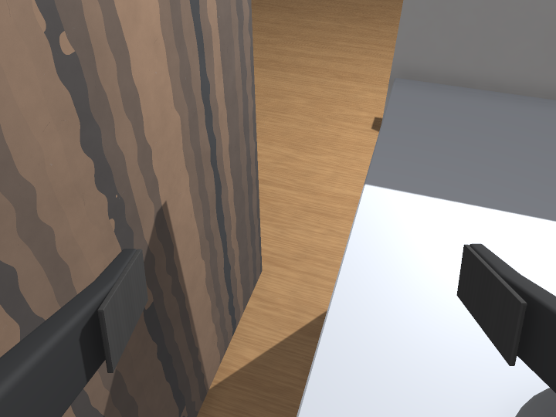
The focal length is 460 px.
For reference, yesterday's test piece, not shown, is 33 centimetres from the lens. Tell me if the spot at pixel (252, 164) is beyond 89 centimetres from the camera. yep
